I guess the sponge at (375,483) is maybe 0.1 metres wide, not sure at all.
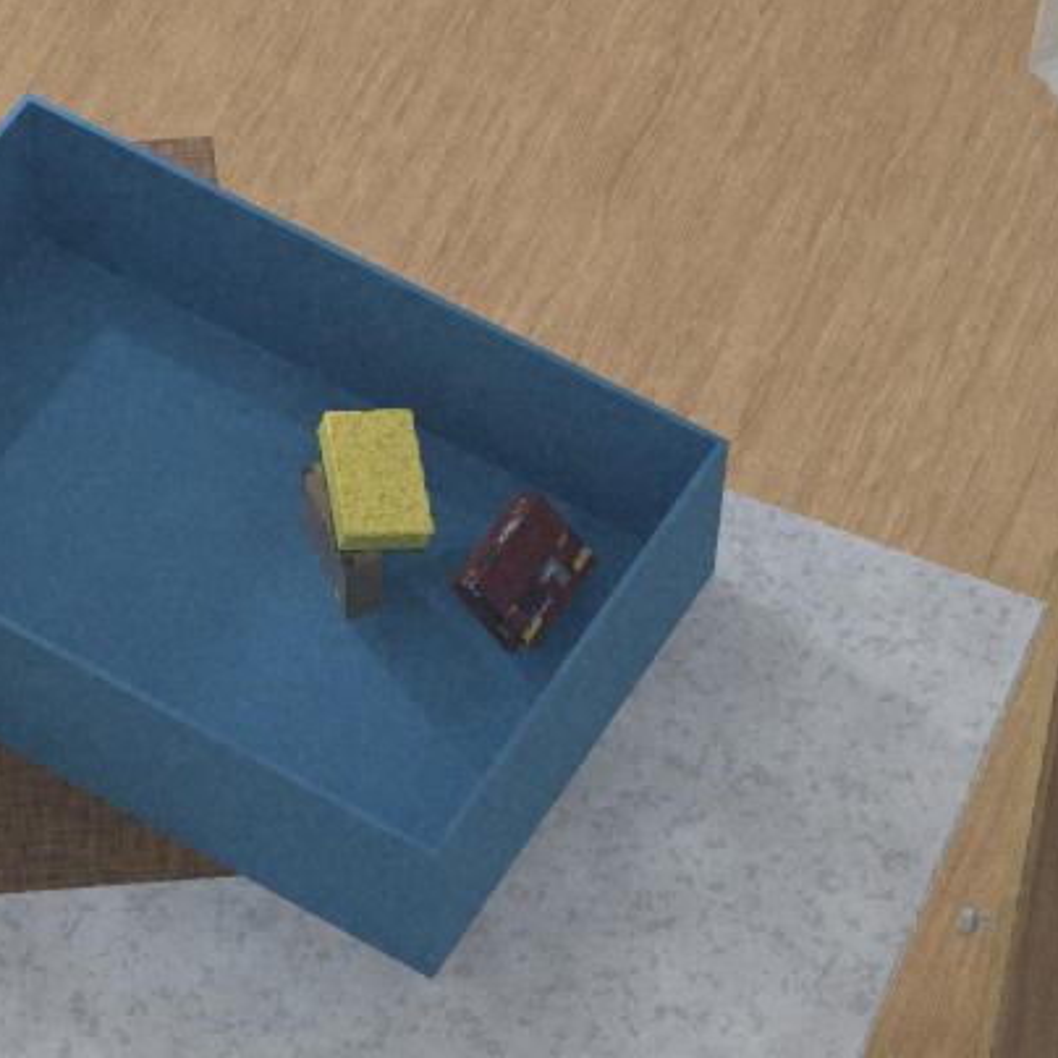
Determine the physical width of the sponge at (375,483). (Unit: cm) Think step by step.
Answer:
Depth ~ 341.9 cm
Endpoints: (325, 490), (423, 473)
Size in the image = sqrt((423 - 325)**2 + (490 - 473)**2) = 99 px
Focal length ~ 4740 px
Actual size = depth * size in the image / focal length = 341.9 * 99 / 4740 = 7.1 cm
